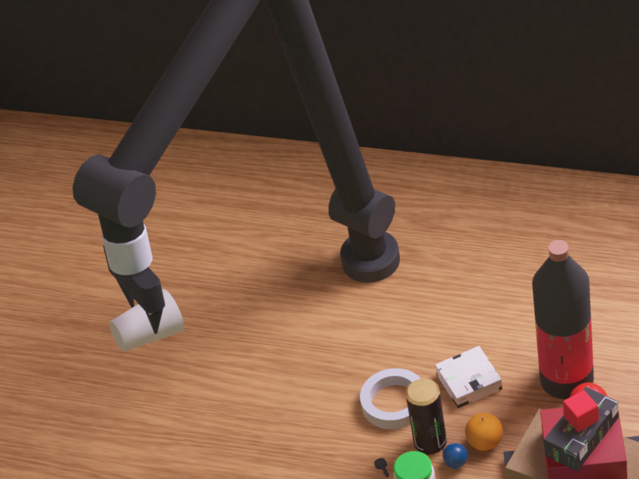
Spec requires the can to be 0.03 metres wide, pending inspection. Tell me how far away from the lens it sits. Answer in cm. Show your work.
Actual size ≈ 5.0 cm
Edges: (410, 419), (442, 414)
Apparent size = √((442 − 410)² + (419 − 414)²) = 32 px
Focal length ≈ 1800 px
Depth = focal length × actual size ÷ apparent size = 1800 × 5.0 ÷ 32 = 281.2 cm
